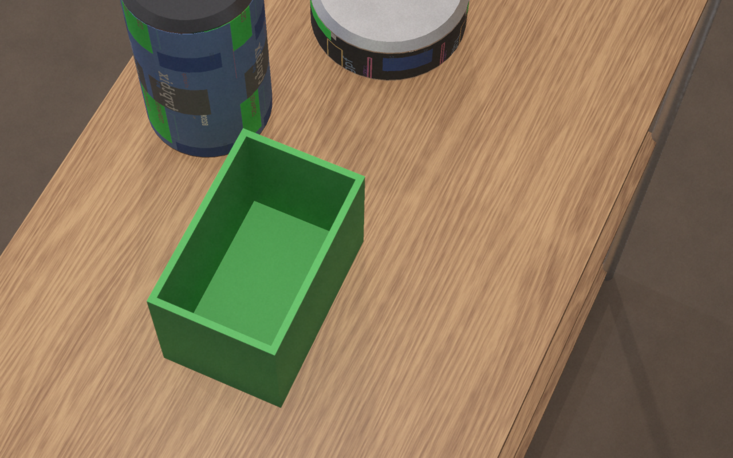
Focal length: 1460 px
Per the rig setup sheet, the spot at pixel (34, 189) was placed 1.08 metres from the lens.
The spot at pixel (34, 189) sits 1.08 metres from the camera.
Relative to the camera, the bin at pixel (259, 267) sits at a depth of 0.63 metres.
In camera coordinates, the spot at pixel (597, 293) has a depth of 1.03 metres.
